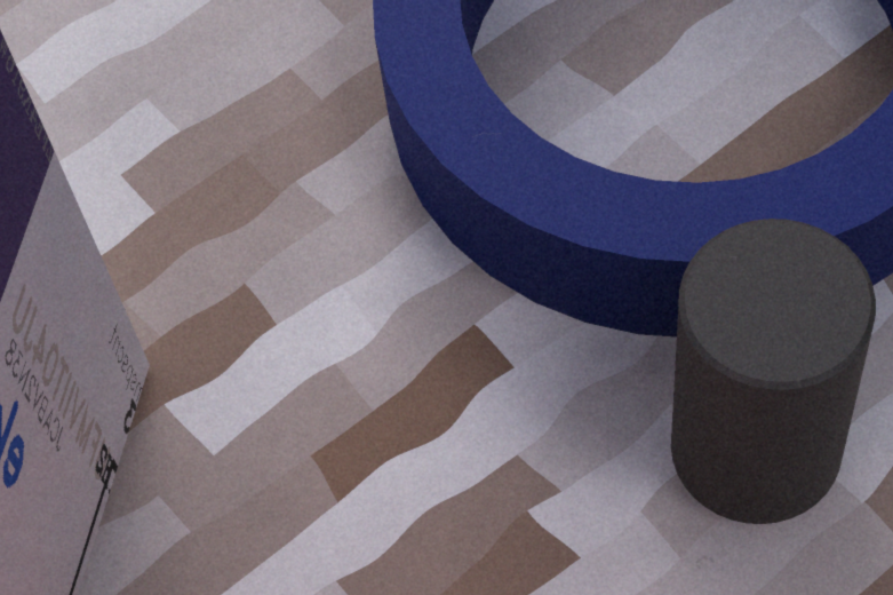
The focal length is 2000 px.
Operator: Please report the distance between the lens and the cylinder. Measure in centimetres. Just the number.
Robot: 27
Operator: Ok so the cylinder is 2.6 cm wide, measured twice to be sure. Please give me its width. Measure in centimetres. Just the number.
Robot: 2.6
